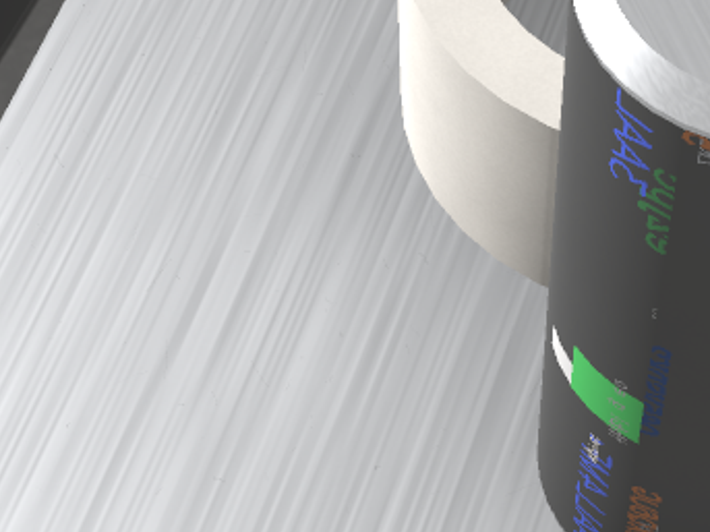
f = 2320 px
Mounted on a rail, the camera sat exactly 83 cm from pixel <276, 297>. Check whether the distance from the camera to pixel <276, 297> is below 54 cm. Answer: No.
